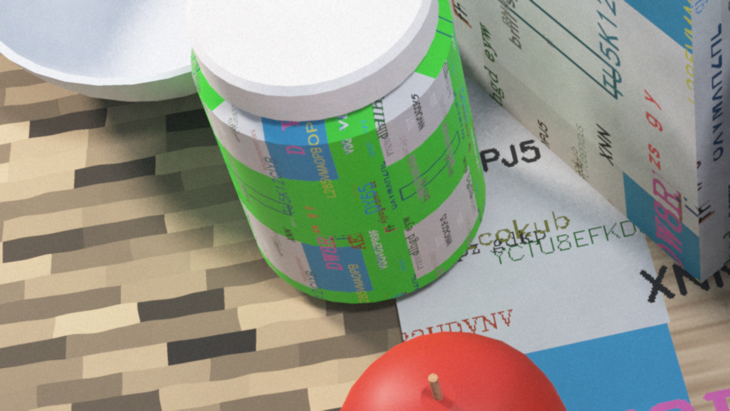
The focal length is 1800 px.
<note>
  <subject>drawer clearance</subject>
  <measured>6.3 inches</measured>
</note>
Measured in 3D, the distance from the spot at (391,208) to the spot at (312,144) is 1.6 inches.
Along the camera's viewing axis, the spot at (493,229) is 22.8 inches out.
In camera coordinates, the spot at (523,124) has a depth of 23.6 inches.
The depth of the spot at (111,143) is 24.8 inches.
